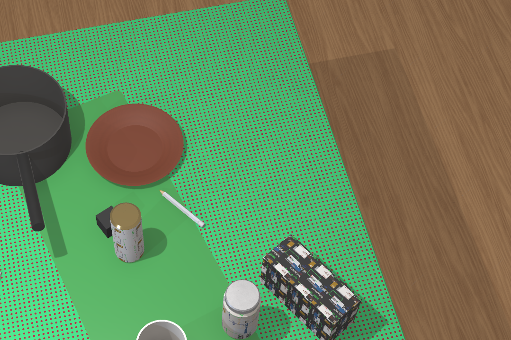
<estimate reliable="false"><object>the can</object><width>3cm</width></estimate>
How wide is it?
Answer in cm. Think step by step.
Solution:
Distance from the camera ≈ 169.3 cm
Endpoints: (112, 234), (142, 230)
Apparent span = √((142 − 112)² + (234 − 230)²) = 30 px
Focal length ≈ 990 px
Physical span = distance from the camera × apparent span ÷ focal length = 169.3 × 30 ÷ 990 = 5.1 cm
